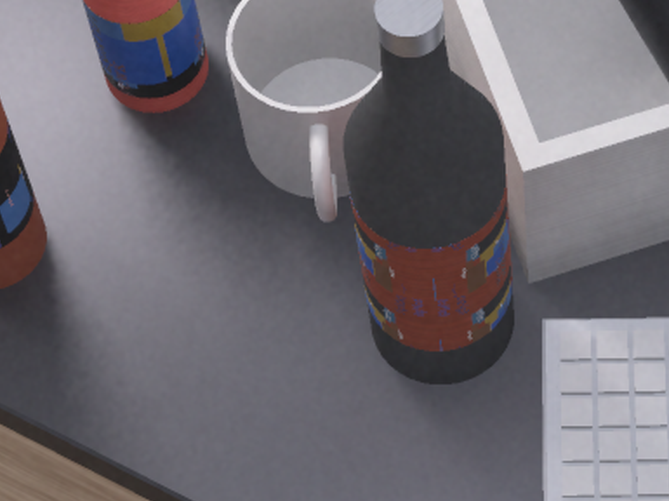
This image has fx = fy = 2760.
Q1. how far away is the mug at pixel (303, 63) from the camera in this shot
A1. ~60.8 inches

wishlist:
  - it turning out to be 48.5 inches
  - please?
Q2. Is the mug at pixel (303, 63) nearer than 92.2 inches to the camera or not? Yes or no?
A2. Yes

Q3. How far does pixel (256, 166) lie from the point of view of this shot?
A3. ~59.7 inches

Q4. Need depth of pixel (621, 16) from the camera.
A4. ~60.7 inches

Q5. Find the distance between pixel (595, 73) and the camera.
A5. ~60.1 inches

